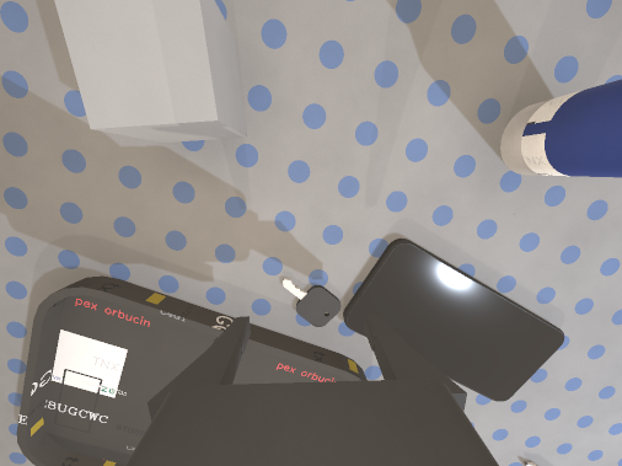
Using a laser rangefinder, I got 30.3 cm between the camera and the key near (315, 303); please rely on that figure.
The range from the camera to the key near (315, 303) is 30.3 cm.
